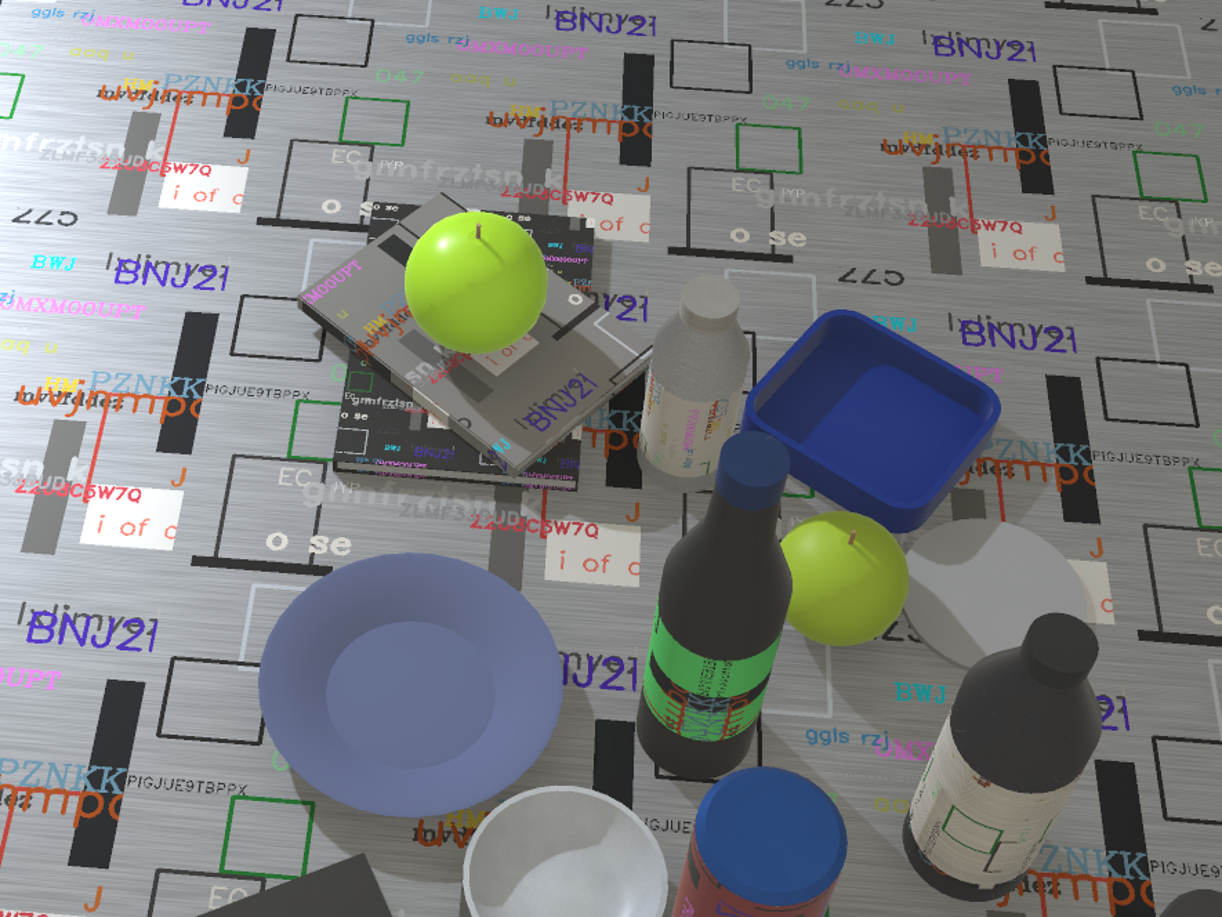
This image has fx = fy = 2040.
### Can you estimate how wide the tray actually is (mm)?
124 millimeters

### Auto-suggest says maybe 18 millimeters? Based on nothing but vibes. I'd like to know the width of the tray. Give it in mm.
124 millimeters

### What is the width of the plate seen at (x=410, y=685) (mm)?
156 millimeters

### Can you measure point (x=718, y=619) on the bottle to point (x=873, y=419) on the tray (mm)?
296 millimeters

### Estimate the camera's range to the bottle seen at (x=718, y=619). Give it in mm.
920 millimeters

